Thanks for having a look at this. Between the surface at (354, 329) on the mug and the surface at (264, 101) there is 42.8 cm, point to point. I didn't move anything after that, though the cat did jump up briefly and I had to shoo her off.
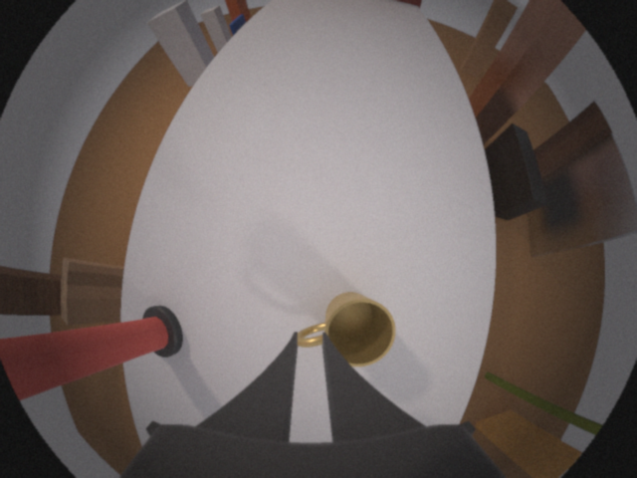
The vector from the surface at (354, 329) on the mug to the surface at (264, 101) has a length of 42.8 cm.
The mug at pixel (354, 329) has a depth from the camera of 26.1 cm.
